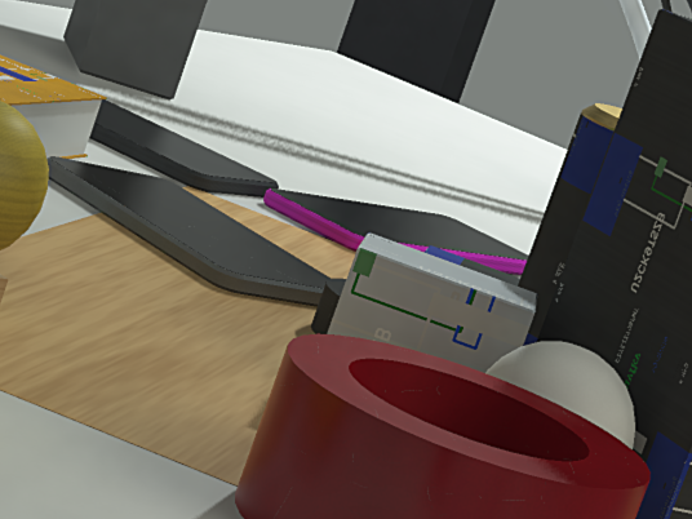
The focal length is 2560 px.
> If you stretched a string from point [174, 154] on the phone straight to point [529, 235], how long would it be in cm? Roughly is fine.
approx. 28 centimeters
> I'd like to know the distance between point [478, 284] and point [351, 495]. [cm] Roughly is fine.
approx. 22 centimeters
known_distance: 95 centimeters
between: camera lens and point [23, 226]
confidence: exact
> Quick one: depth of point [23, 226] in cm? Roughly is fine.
95 centimeters
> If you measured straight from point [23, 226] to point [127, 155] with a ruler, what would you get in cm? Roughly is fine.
approx. 35 centimeters
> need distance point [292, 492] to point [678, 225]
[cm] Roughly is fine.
approx. 22 centimeters
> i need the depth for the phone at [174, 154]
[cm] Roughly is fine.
approx. 130 centimeters
